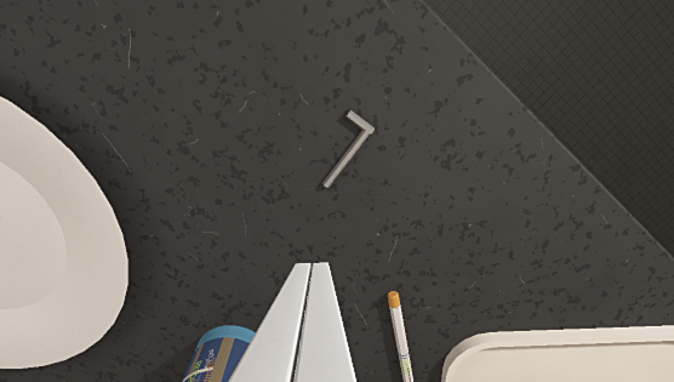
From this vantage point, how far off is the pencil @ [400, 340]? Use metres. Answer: about 0.332 m
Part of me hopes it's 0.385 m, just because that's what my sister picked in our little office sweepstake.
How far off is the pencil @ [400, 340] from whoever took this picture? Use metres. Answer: about 0.332 m
